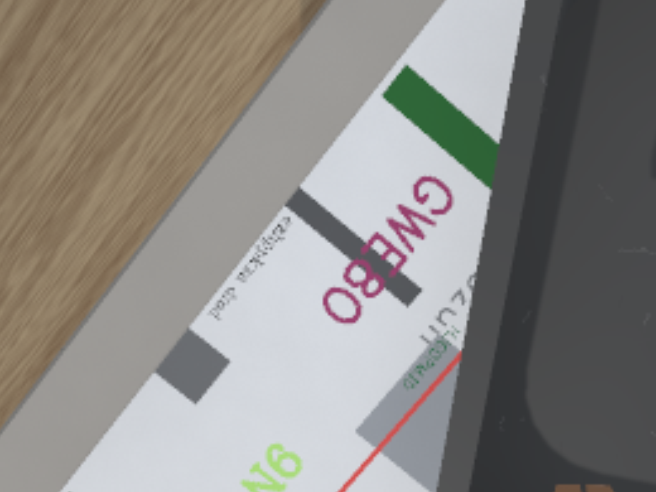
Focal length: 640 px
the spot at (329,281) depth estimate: 18.3 centimeters
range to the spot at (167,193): 95.9 centimeters
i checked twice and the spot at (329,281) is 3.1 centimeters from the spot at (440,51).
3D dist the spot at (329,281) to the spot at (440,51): 3.1 centimeters
